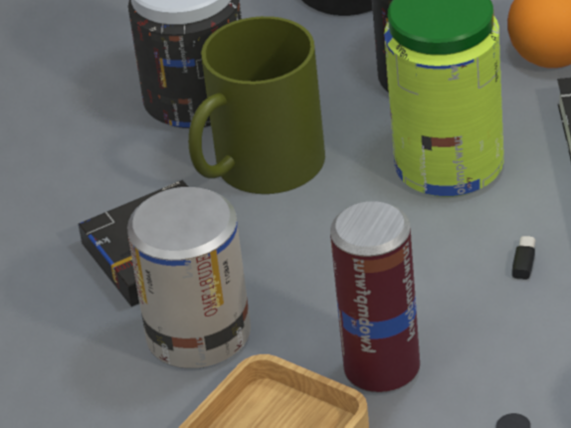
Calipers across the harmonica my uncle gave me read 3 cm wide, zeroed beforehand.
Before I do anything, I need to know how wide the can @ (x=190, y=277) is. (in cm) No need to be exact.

roughly 7 cm

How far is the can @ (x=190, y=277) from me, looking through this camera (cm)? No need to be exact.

roughly 154 cm

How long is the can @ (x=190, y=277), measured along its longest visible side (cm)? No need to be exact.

roughly 13 cm

